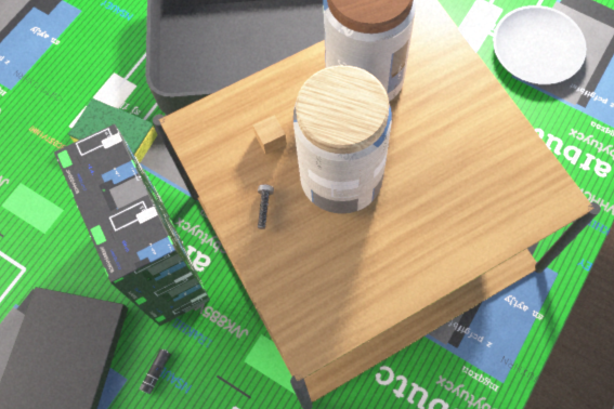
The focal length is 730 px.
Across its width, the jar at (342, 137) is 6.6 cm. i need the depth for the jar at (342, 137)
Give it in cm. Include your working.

Actual size = 6.6 cm (from the question)
Opposite edges: (296, 140), (388, 140)
Apparent size = 388 - 296 = 92 px
Distance from the camera = focal length * actual size / apparent size = 730 * 6.6 / 92 = 52.4 cm
